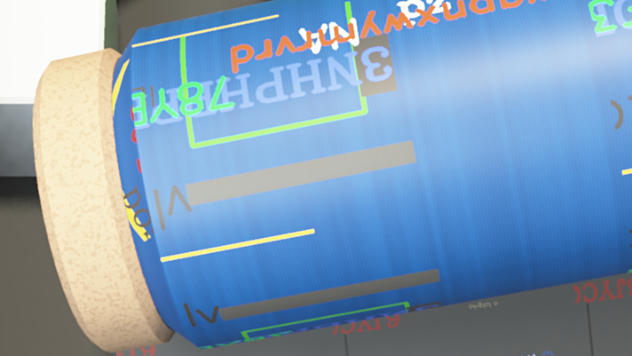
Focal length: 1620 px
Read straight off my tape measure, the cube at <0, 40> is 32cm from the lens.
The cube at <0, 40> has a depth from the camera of 32cm.
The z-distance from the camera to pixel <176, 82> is 21.5cm.
